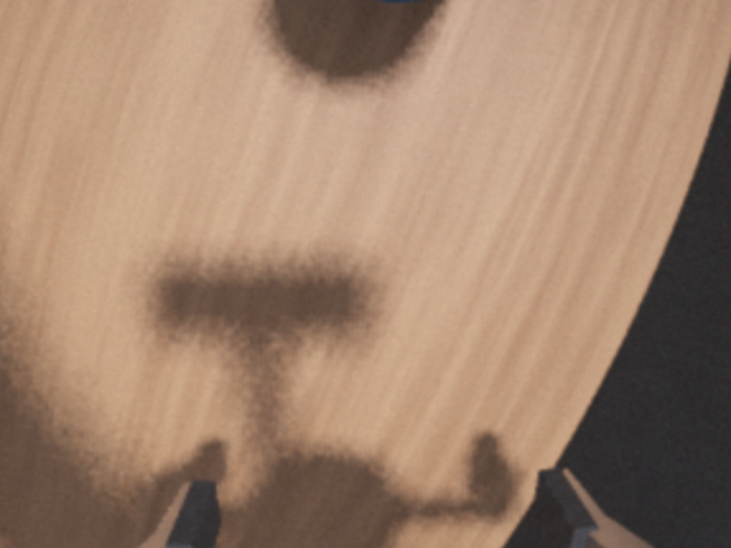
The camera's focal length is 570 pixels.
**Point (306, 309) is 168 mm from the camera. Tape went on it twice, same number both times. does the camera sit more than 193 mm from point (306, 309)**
no

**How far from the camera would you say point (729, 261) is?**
383 mm

